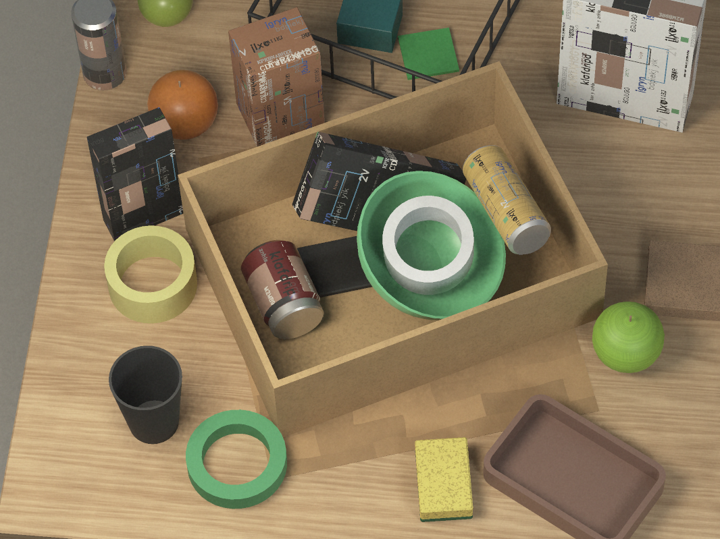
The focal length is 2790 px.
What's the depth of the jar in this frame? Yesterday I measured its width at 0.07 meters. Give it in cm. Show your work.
True size ~ 7.0 cm (as stated)
Endpoints: (255, 301), (309, 276)
Size in pixels = sqrt((309 - 255)**2 + (301 - 276)**2) = 60 px
Depth = focal length * true size / size in pixels = 2790 * 7.0 / 60 = 325.5 cm
